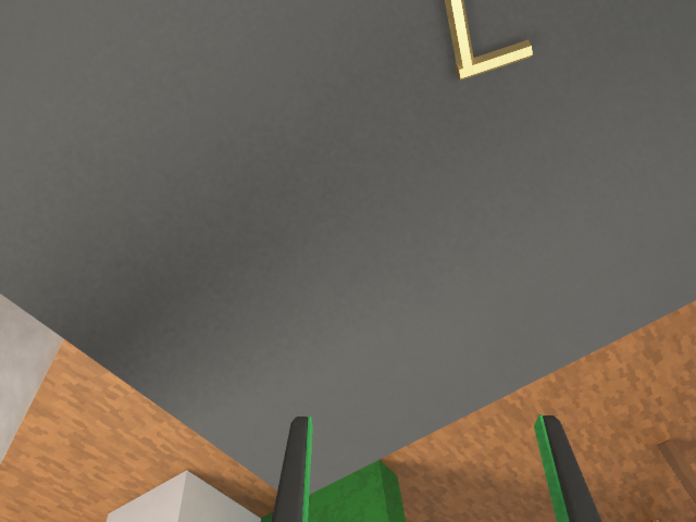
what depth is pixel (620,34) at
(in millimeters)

221 mm

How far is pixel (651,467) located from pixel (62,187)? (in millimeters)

2182 mm

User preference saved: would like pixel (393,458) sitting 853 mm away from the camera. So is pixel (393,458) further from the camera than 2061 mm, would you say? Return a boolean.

false

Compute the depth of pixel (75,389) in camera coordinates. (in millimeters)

1470 mm

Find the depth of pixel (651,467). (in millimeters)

1910 mm

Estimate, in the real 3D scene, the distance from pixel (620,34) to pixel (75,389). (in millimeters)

1568 mm

